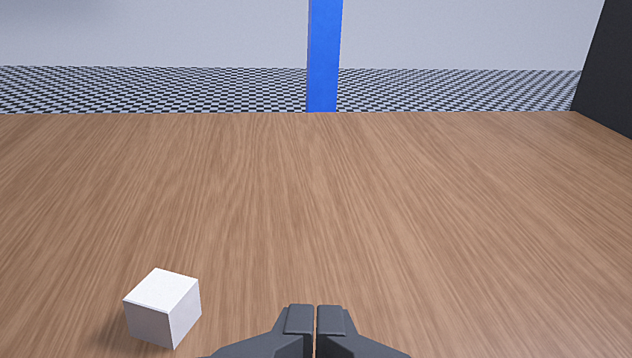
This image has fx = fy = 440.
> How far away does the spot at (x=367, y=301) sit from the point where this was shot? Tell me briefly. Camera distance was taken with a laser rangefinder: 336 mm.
The distance from the camera to the spot at (x=367, y=301) is 336 mm.
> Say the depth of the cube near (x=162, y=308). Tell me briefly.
Seen from the camera, the cube near (x=162, y=308) lies at a depth of 275 mm.
